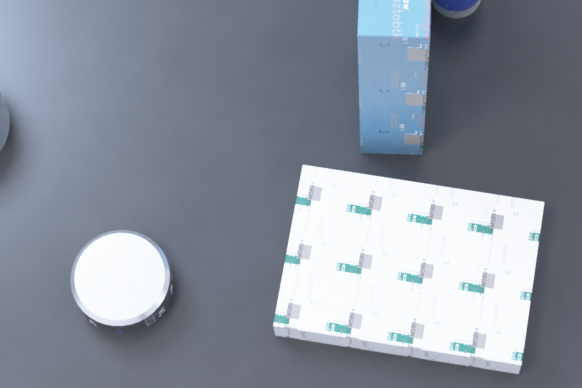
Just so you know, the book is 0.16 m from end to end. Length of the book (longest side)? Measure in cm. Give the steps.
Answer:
Physical size ≈ 16.0 cm (given)
There's nothing to calculate: the length is 16.0 cm.
